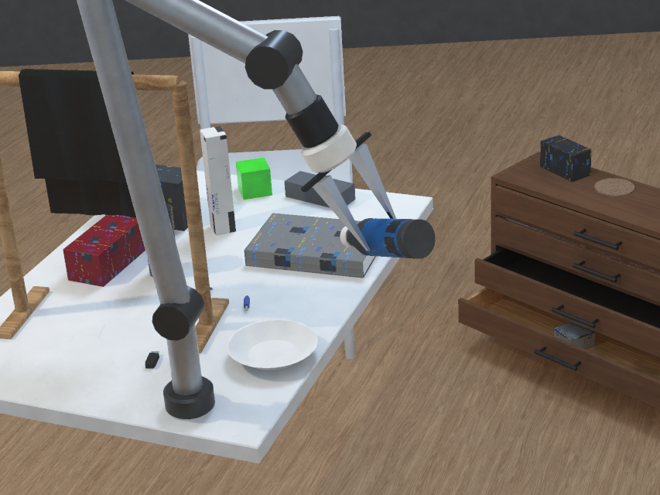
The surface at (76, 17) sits 5.88m from the camera.
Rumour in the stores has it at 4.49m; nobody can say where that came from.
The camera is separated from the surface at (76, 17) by 5.88m.
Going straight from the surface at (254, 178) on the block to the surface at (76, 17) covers 3.49m.
